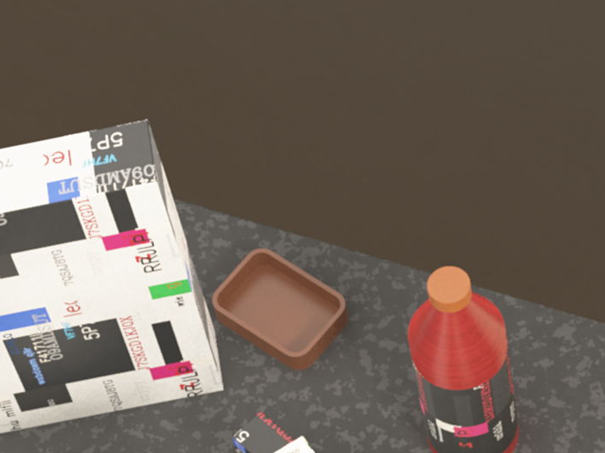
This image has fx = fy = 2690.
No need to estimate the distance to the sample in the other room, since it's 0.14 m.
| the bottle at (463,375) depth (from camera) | 1.92 m |
